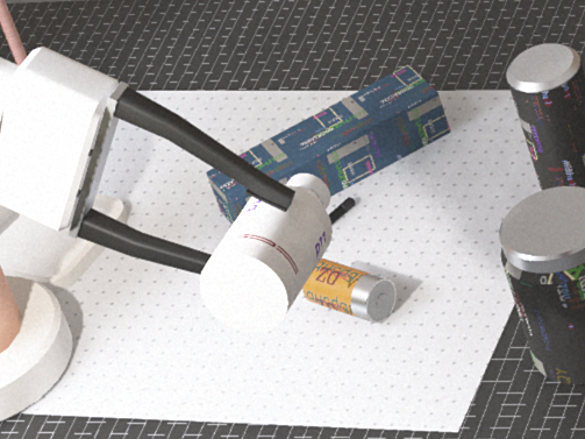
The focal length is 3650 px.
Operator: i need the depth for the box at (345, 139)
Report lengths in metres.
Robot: 2.71 metres or so.
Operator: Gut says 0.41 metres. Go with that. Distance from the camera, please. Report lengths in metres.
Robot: Around 2.71 metres.
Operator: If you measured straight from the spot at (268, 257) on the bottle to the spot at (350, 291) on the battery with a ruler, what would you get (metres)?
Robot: My estimate is 0.35 metres.
